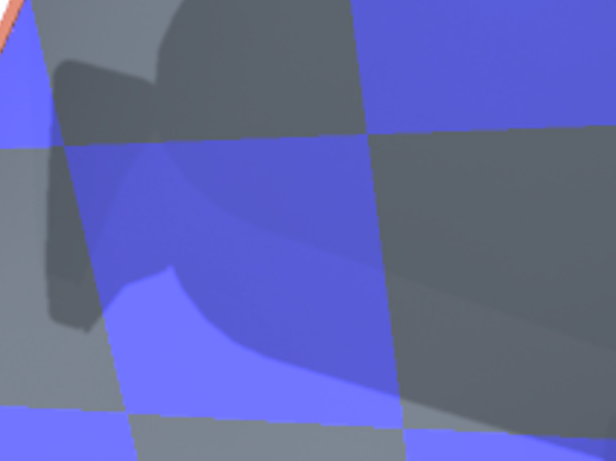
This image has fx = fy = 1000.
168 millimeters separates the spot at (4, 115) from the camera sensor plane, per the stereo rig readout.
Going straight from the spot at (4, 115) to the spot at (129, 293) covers 37 millimeters.
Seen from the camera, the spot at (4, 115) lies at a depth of 168 millimeters.
